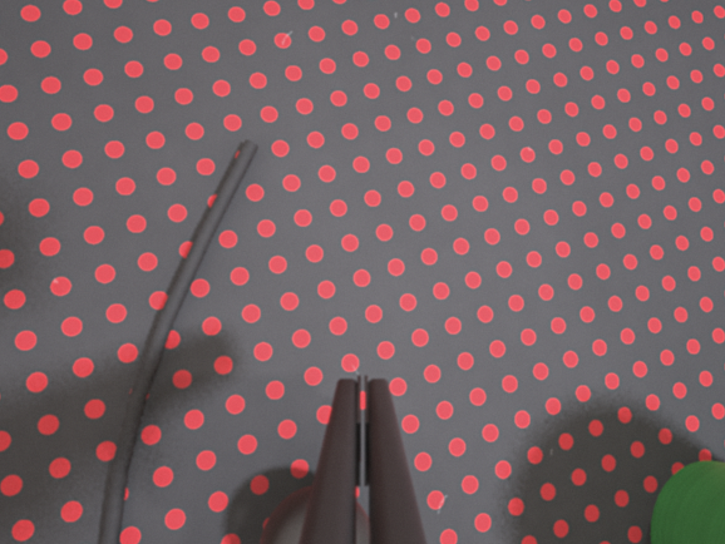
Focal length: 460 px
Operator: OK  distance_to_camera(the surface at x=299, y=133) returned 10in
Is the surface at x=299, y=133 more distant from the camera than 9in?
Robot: yes
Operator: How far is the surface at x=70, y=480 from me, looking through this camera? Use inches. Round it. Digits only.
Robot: 8
